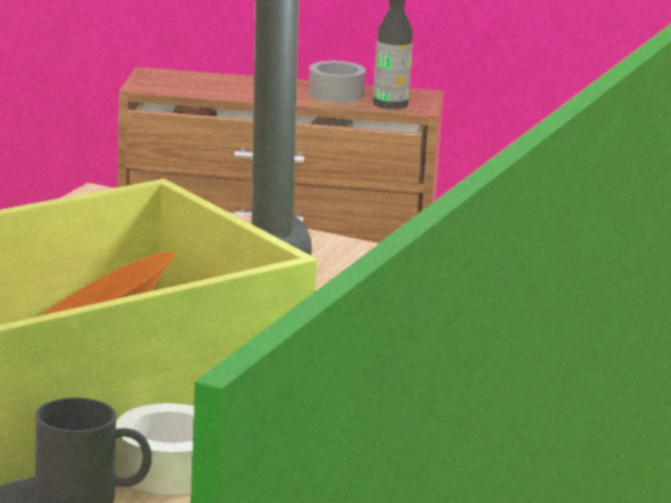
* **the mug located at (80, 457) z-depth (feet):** 7.2
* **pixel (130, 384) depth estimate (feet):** 7.6
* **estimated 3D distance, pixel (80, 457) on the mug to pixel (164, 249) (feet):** 1.7
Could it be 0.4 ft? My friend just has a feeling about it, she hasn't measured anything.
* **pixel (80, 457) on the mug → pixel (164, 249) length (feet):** 1.7
